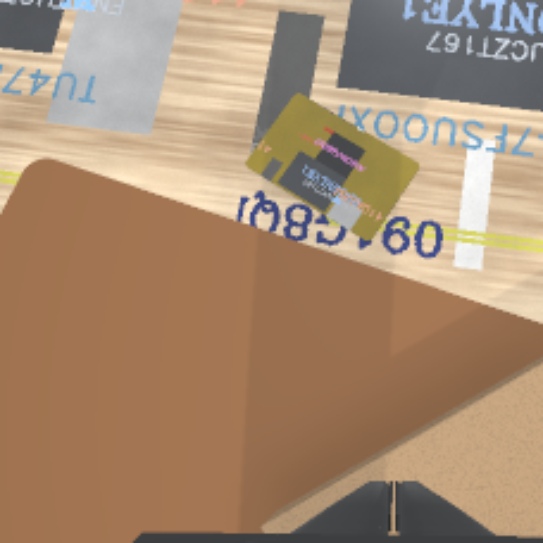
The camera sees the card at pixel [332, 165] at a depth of 13.4 inches.
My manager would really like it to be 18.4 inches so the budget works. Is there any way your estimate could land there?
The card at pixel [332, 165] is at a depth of 13.4 inches.
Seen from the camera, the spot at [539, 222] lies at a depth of 12.1 inches.
